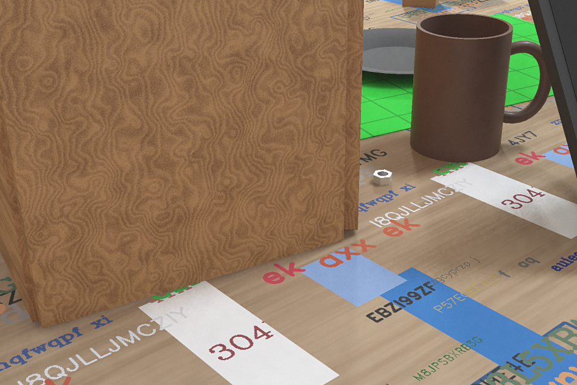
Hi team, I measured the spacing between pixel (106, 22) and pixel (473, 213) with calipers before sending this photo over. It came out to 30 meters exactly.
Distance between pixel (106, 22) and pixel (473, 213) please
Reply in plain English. Roughly 0.299 meters. The 30 meters figure must have the wrong number or unit.
